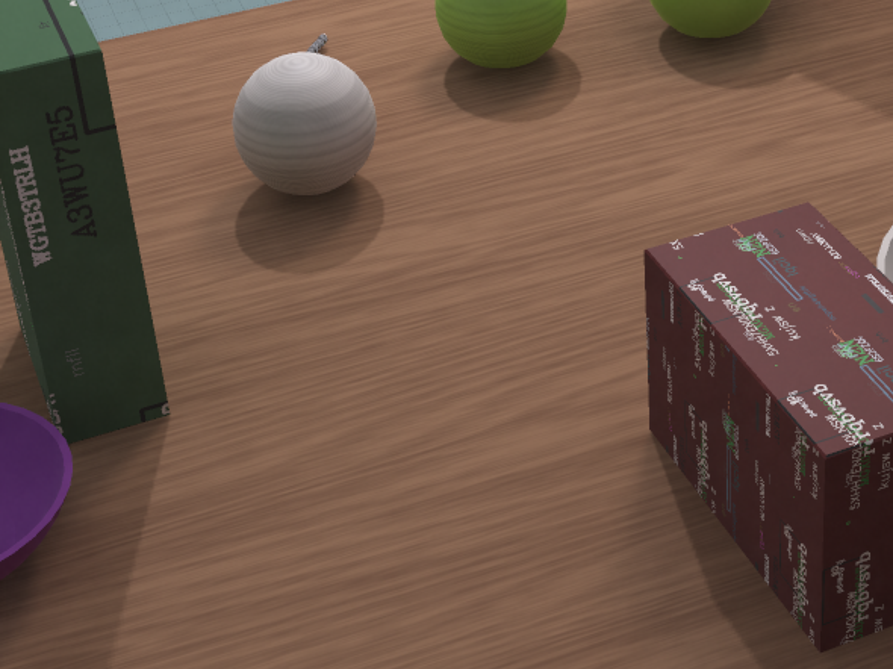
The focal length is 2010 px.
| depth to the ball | 0.88 metres |
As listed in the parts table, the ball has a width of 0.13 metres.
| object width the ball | 0.13 metres |
